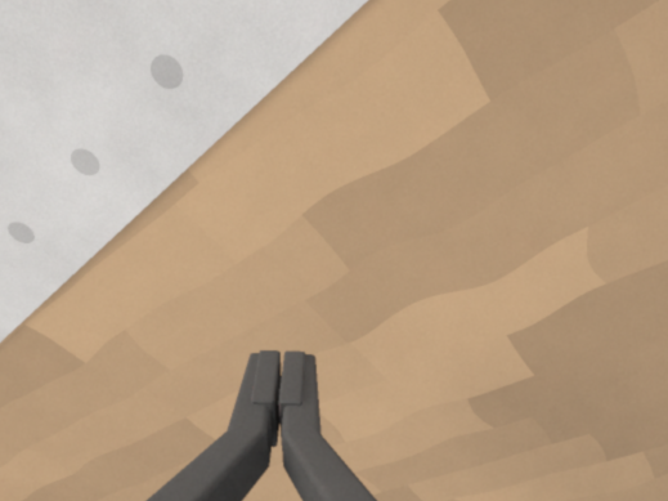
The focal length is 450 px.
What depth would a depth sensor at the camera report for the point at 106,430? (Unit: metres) 0.236m.
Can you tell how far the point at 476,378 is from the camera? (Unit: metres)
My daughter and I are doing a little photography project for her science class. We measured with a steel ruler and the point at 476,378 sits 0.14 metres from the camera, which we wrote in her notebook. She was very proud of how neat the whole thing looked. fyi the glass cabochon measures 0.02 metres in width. 0.14m.
